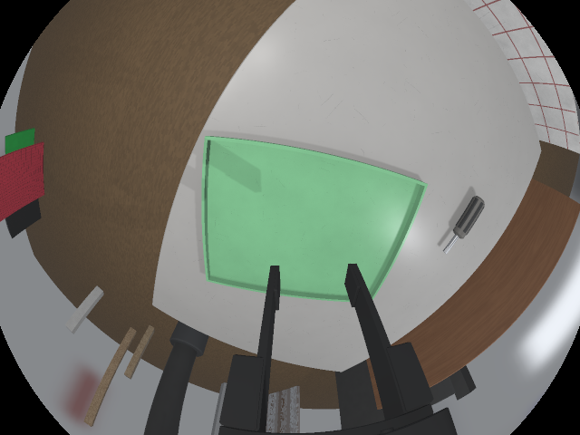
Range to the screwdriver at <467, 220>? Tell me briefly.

Maybe 192 mm.

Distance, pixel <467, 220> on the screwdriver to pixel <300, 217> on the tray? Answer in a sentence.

I'd say 241 mm.

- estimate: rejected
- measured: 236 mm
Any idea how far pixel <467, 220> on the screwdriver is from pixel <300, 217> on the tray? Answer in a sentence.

That's given as 236 mm.

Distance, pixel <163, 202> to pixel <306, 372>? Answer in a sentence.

It comes to 2242 mm.

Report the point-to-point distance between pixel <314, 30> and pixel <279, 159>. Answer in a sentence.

I get 143 mm.

